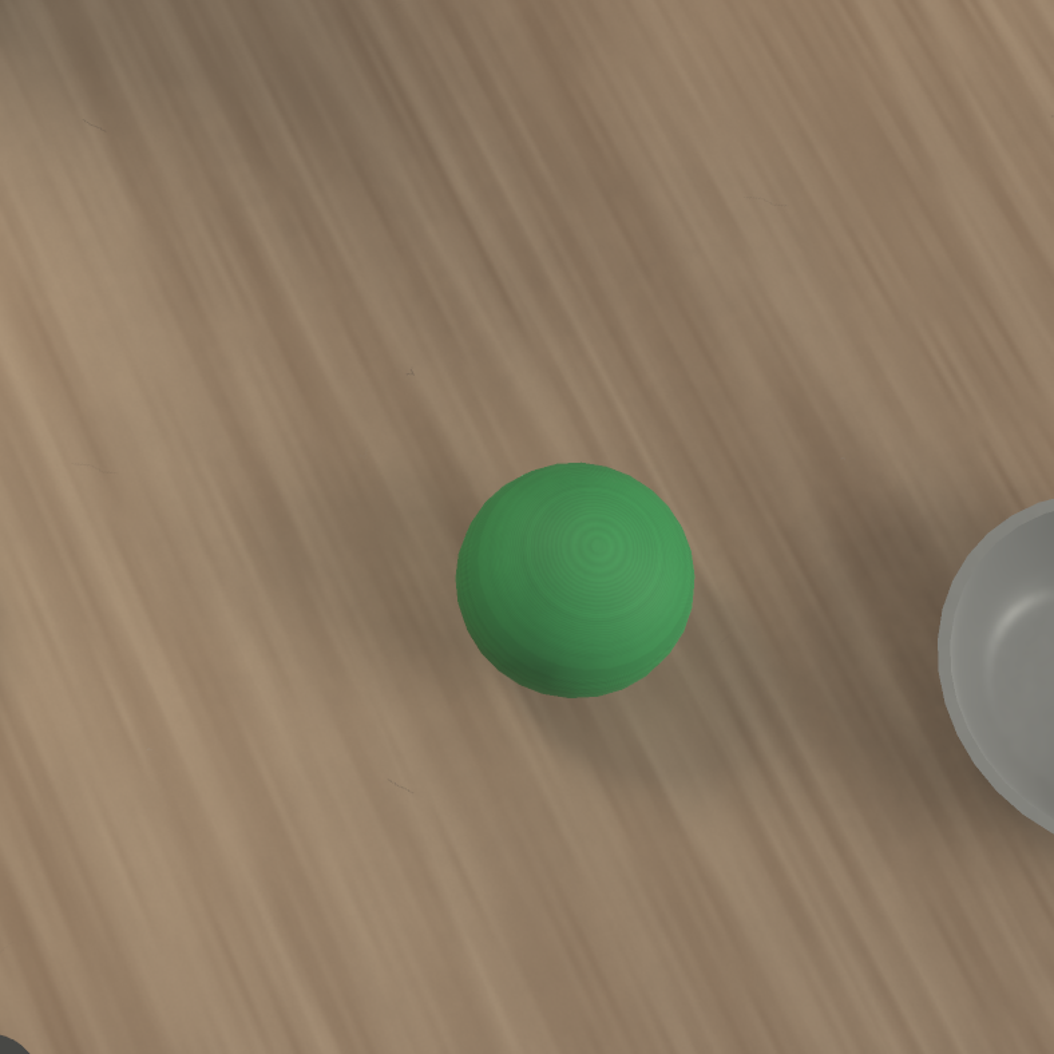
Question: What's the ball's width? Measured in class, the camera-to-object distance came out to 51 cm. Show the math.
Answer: Distance from the camera = 51.0 cm (as stated)
Endpoints: (456, 580), (693, 580)
Apparent size = 693 − 456 = 237 px
Focal length ≈ 2220 px
Physical size = distance from the camera × apparent size ÷ focal length = 51.0 × 237 ÷ 2220 = 5.4 cm
